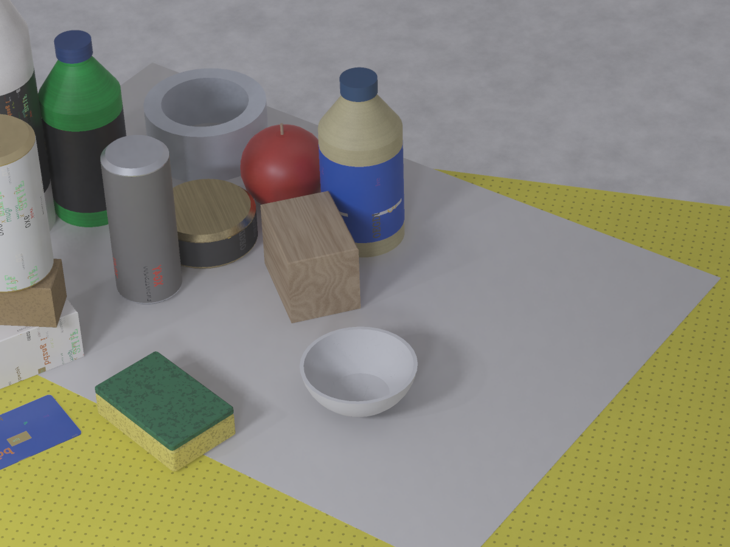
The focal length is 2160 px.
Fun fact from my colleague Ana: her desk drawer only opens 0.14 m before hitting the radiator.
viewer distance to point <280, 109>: 3.58 m.
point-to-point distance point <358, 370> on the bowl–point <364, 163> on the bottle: 0.17 m.
